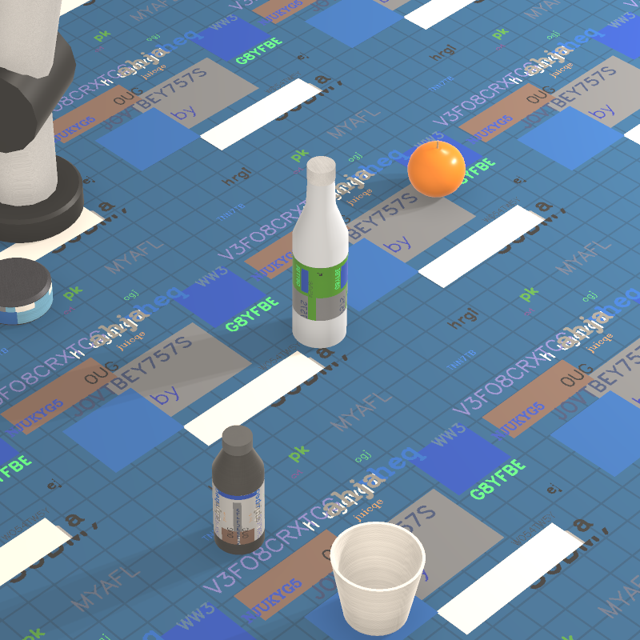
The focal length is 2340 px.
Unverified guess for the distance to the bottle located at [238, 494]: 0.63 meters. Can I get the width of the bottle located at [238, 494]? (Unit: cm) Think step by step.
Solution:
Distance from the camera ≈ 229.7 cm
Endpoints: (212, 490), (264, 490)
Apparent span = 264 − 212 = 52 px
Real span = distance from the camera × apparent span / focal length = 229.7 × 52 / 2340 = 5.1 cm
